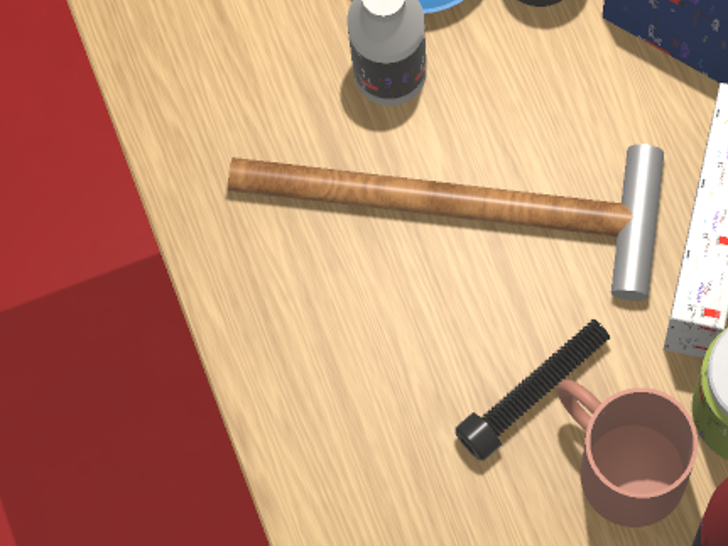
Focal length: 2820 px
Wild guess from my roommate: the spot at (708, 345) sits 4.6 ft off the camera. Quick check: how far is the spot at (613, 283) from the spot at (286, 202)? about 0.8 ft
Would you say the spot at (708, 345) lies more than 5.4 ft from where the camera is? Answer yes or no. yes
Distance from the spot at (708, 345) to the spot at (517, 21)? about 1 ft
